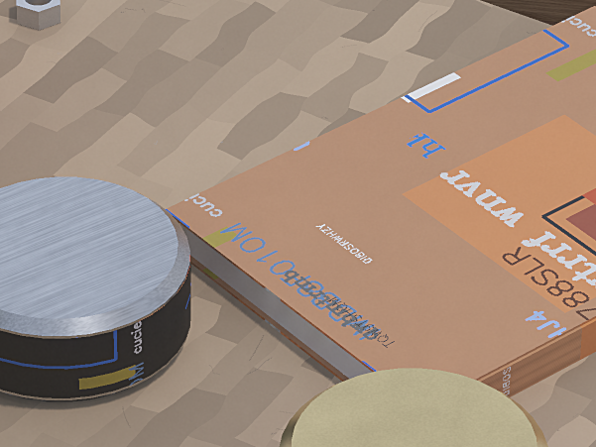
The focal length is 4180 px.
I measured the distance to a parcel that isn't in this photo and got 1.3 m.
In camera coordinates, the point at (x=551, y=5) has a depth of 2.73 m.
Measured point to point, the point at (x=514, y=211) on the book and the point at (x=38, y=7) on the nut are 0.21 m apart.
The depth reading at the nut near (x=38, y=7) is 1.54 m.
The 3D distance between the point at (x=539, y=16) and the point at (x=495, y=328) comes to 1.35 m.
